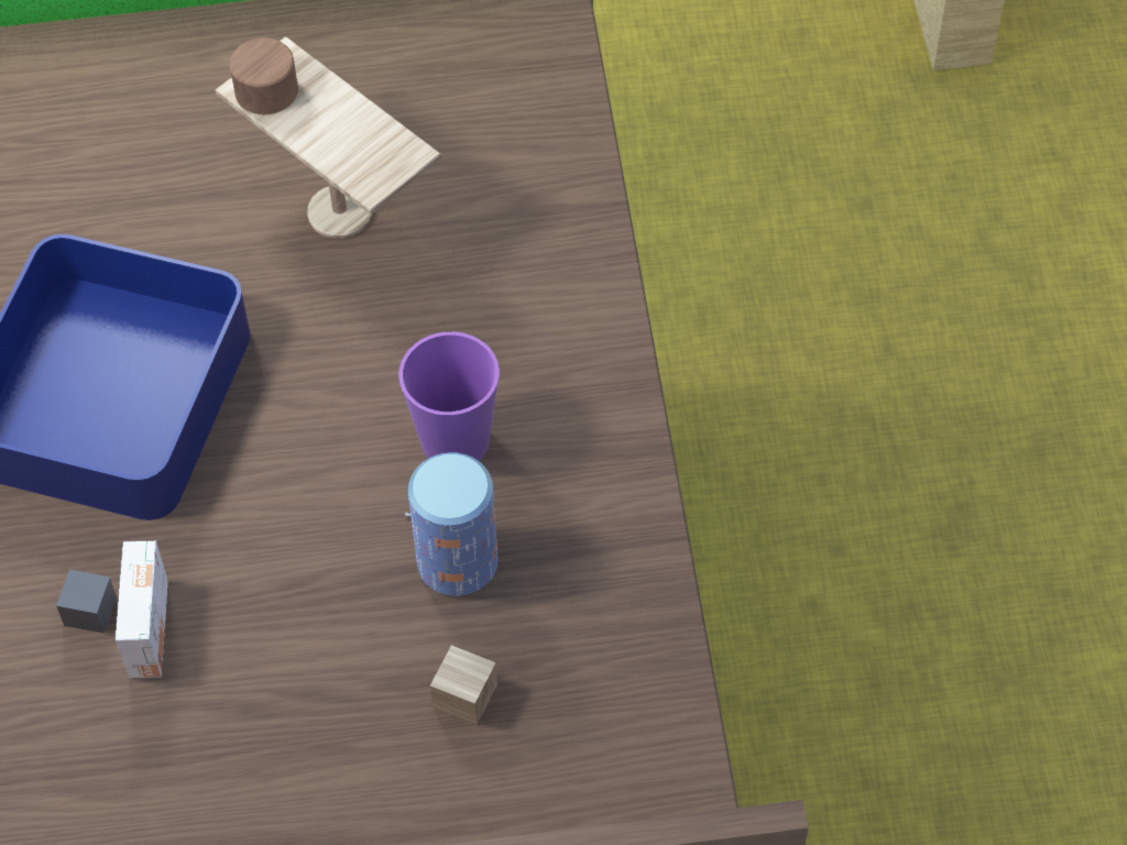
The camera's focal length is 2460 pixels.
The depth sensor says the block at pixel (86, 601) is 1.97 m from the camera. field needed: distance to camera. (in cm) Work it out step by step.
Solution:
Distance ≈ 197.0 cm (your figure)
Answer: 197.0 cm
